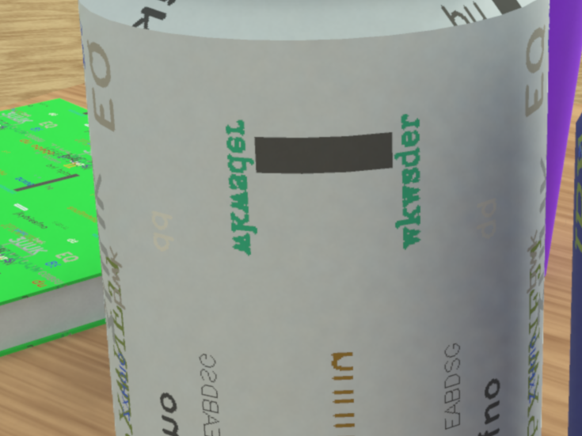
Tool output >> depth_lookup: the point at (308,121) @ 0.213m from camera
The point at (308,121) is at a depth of 0.213m.
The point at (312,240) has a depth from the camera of 0.219m.
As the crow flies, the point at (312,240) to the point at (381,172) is 0.013m.
